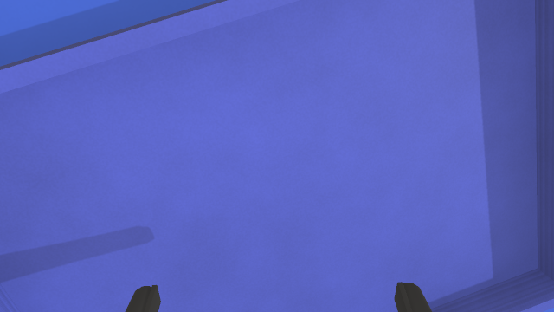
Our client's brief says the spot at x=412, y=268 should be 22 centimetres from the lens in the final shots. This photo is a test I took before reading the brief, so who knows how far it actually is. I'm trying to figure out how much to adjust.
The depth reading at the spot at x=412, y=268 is 18.5 centimetres.
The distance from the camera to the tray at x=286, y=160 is 15.3 centimetres.
